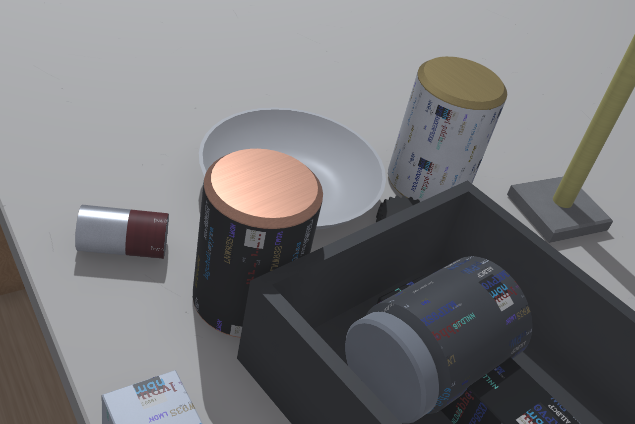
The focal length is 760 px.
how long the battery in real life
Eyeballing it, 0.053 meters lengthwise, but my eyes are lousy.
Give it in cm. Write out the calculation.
Depth ≈ 52.5 cm
Edge pixels: (75, 227), (166, 236)
Size in the image = √((166 - 75)² + (236 - 227)²) = 91 px
True size = depth × size in the image / focal length = 52.5 × 91 / 760 = 6.3 cm
